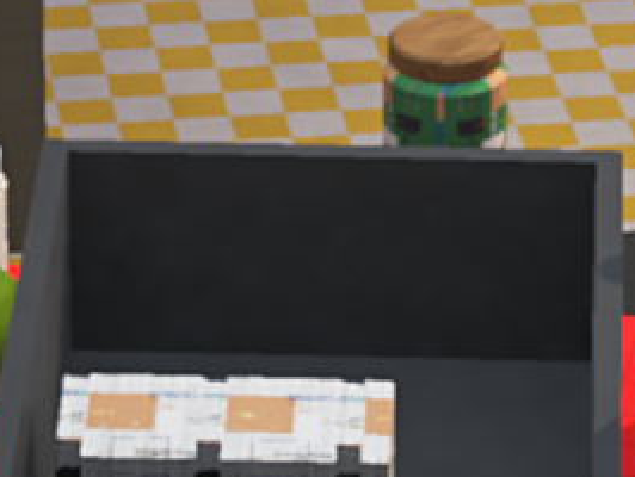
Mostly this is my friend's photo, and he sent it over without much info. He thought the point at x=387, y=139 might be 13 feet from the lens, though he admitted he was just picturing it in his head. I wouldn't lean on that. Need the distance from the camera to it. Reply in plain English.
Seen from the camera, the point at x=387, y=139 lies at a depth of 11.1 feet.
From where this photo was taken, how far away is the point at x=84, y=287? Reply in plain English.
The distance between the lens and the point at x=84, y=287 is 10.9 feet.
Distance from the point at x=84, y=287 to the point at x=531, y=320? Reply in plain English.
A string stretched from the point at x=531, y=320 to the point at x=84, y=287 would measure 0.8 feet.
